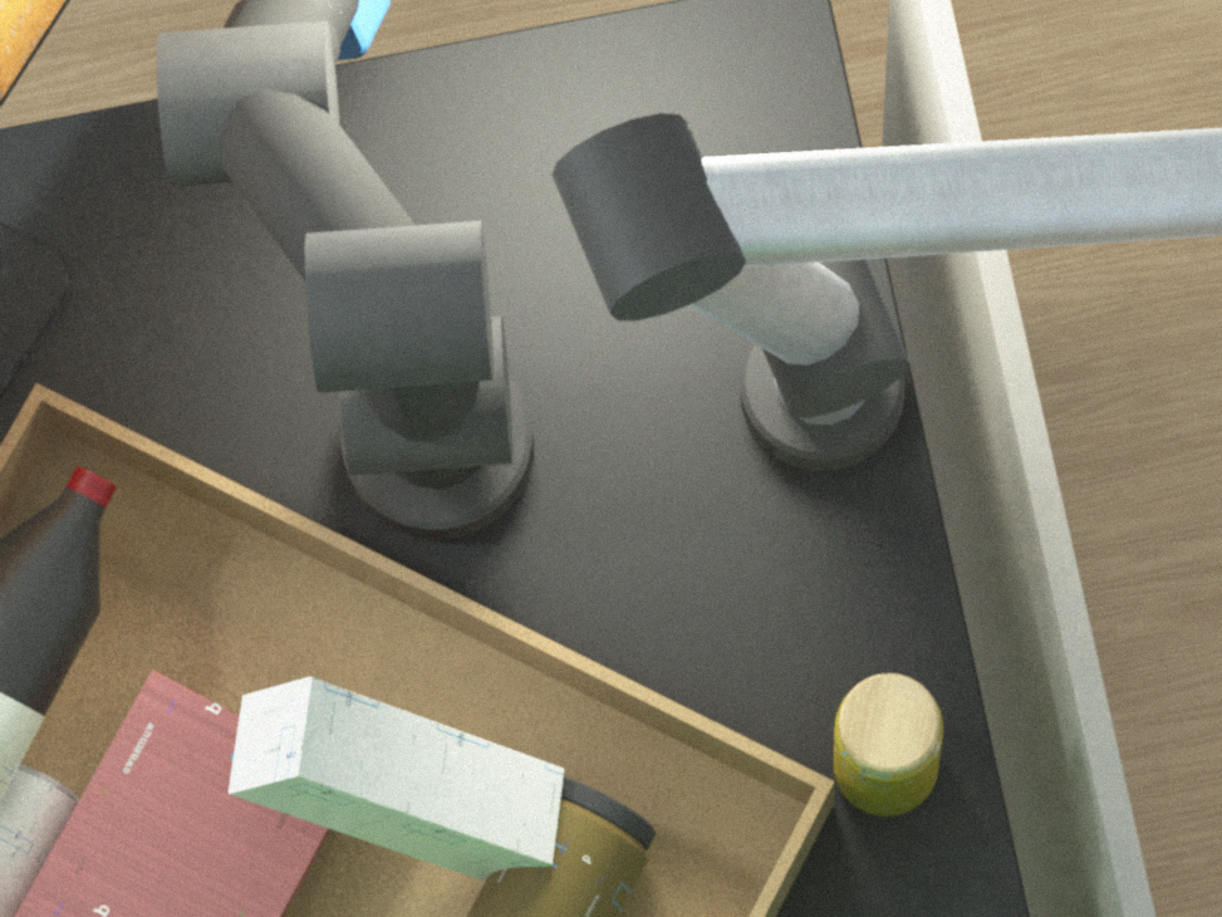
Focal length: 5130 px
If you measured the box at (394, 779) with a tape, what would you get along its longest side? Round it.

0.2 metres

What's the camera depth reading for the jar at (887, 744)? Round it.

3.3 metres

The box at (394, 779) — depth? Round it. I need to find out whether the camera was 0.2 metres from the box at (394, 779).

3.3 metres

